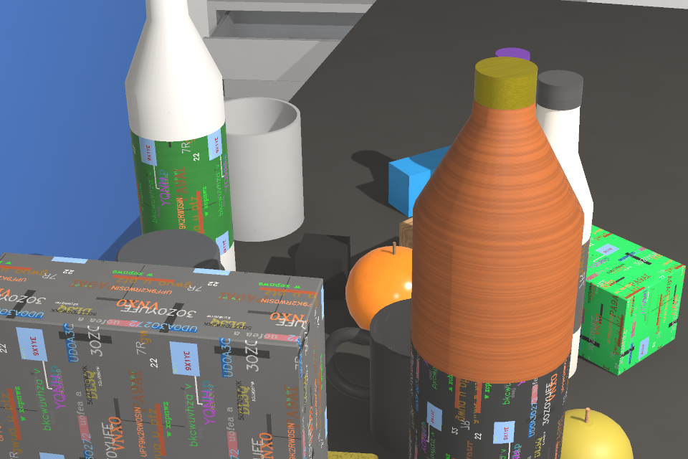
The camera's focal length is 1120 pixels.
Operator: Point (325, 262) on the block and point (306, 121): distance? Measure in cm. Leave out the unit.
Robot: 38
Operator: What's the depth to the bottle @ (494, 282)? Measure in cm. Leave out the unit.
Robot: 55
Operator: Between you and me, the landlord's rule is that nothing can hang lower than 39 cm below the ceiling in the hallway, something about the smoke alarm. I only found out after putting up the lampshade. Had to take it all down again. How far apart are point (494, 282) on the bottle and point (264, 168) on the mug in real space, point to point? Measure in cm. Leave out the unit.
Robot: 48
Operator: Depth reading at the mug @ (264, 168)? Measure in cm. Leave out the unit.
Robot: 99
